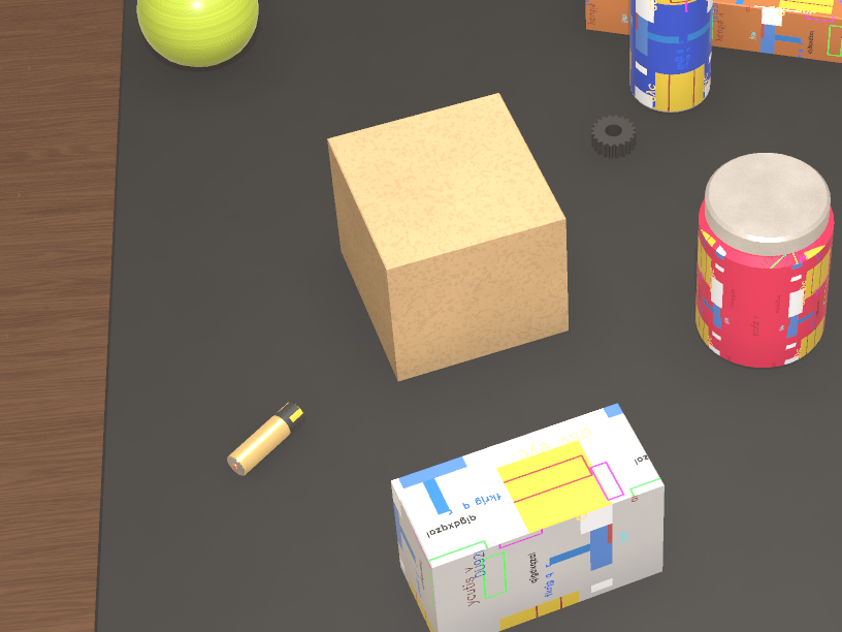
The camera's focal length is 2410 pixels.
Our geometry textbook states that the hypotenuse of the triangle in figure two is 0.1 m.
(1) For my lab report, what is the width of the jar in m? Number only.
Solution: 0.08
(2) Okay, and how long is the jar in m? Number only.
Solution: 0.13
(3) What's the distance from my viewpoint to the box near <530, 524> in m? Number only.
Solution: 1.25
